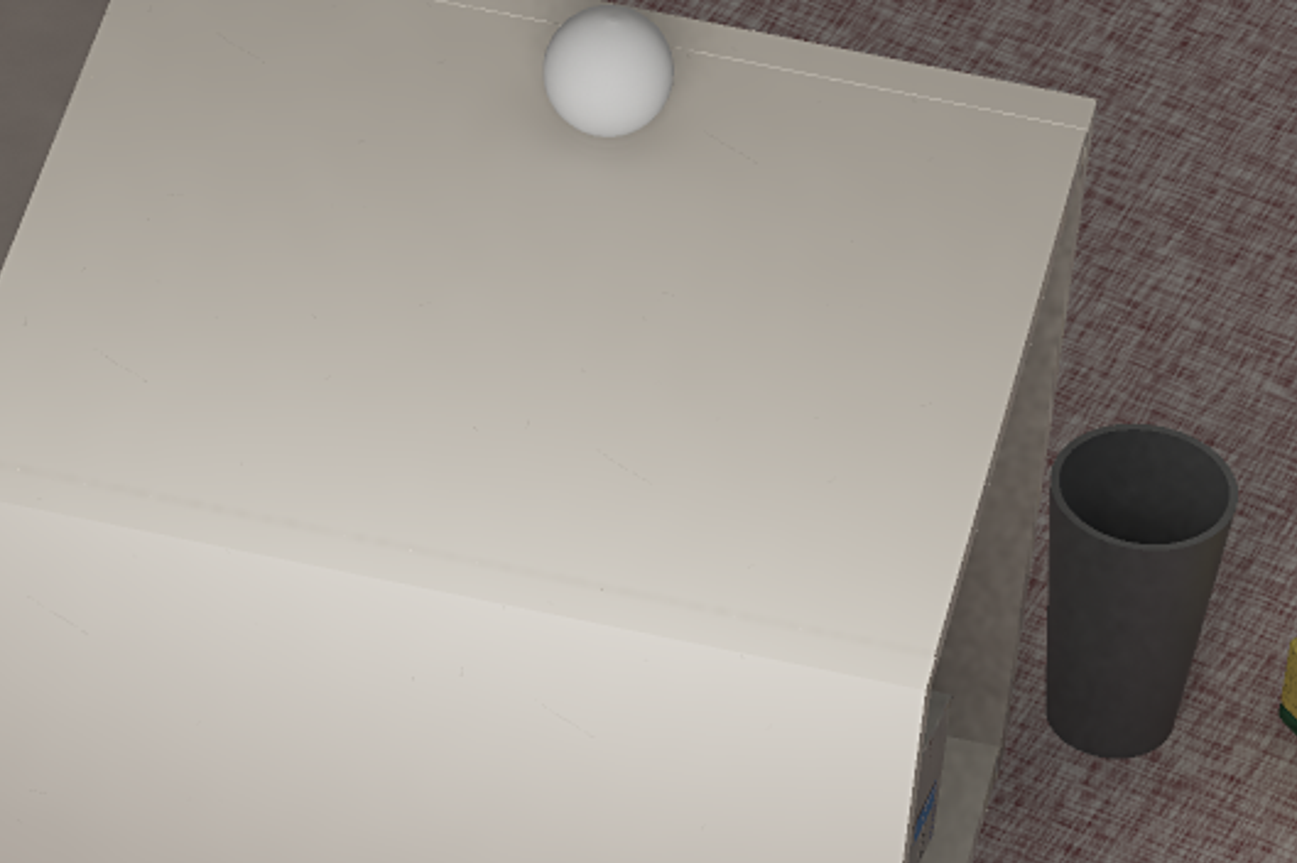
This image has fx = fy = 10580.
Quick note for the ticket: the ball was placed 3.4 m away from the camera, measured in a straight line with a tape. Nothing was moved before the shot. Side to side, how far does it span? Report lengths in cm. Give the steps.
Distance = 340.0 cm (given)
Edge pixels: (562, 116), (654, 24)
Span in the image = sqrt((654 - 562)^2 + (116 - 24)^2) = 130 px
Actual span = distance * span in the image / focal length = 340.0 * 130 / 10580 = 4.2 cm
